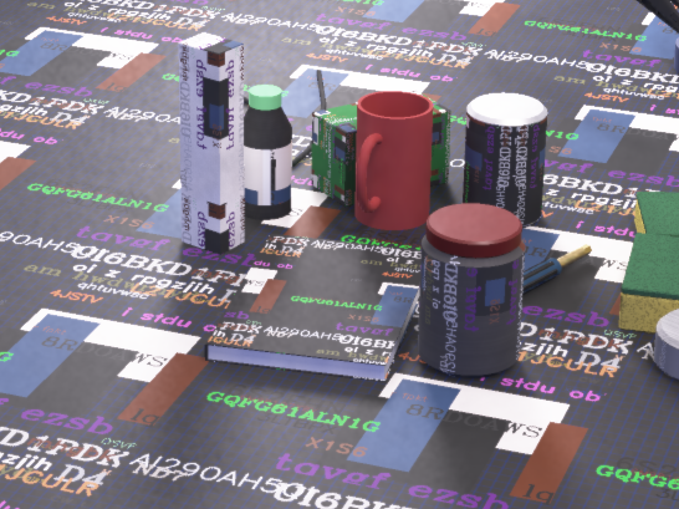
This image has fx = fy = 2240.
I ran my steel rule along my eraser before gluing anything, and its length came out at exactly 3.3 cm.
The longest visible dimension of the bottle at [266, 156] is 13 cm.
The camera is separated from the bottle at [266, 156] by 205 cm.
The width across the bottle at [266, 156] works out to 4 cm.
